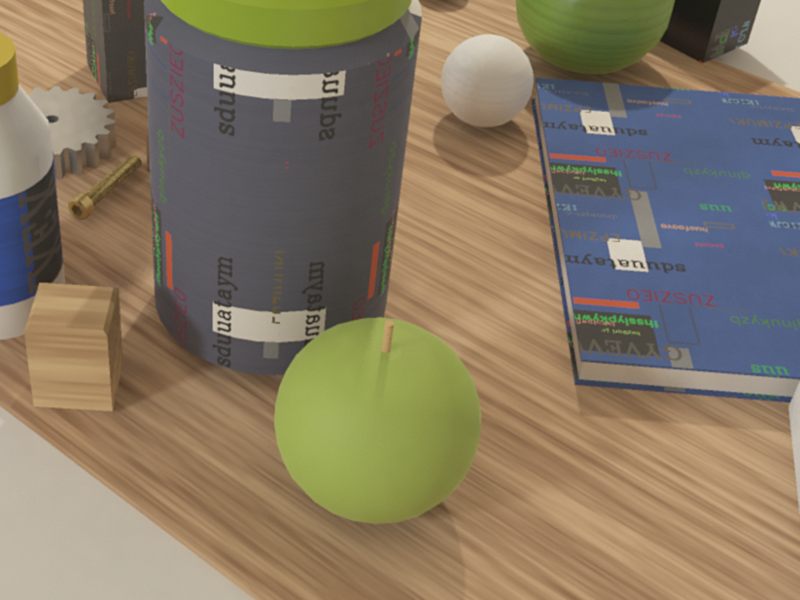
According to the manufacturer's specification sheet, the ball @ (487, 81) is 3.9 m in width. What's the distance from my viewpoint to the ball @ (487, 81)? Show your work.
3.9 m can't be right, so I'll go by the picture.
True span: about 3.9 cm
Endpoints: (440, 81), (533, 81)
Span in pixels = 533 - 440 = 93 px
Focal length: about 1210 px
Distance = focal length * true span / span in pixels = 1210 * 3.9 / 93 = 50.7 cm
